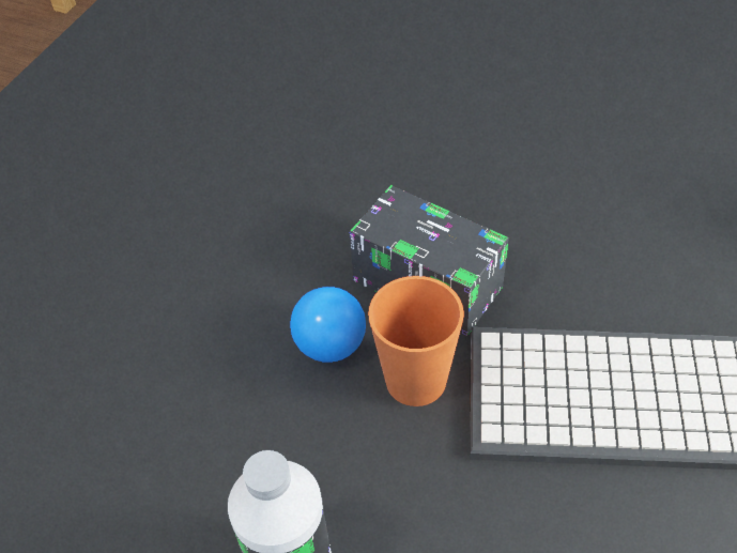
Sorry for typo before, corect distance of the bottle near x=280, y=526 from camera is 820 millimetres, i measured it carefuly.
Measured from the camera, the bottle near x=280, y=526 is 820 millimetres away.
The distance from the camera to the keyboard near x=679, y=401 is 1035 millimetres.
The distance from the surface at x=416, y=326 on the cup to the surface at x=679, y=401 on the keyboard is 312 millimetres.
